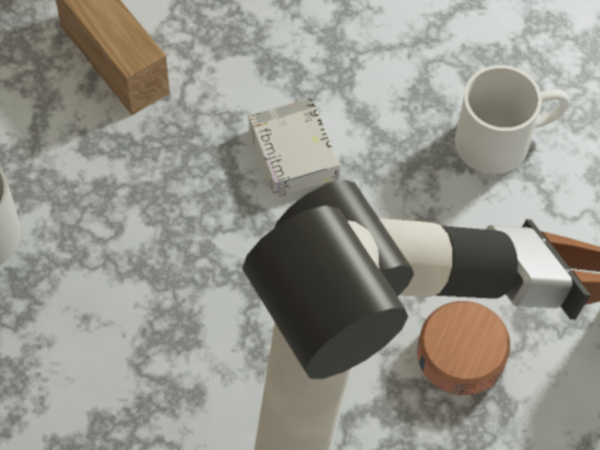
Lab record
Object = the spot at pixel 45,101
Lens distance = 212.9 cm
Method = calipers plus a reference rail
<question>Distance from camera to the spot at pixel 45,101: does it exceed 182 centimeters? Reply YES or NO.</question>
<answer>YES</answer>
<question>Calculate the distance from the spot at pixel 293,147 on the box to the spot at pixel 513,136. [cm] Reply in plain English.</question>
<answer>A string stretched from the spot at pixel 293,147 on the box to the spot at pixel 513,136 would measure 28.8 centimeters.</answer>
